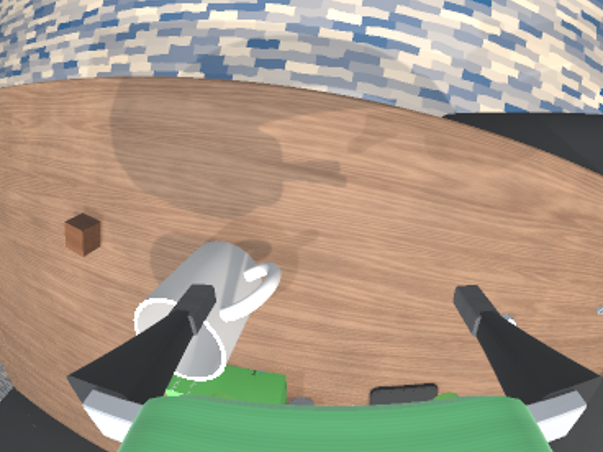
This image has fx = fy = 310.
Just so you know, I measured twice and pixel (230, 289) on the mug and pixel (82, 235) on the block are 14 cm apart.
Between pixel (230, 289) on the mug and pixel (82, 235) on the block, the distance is 14 cm.
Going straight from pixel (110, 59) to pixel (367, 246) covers 90.6 cm.
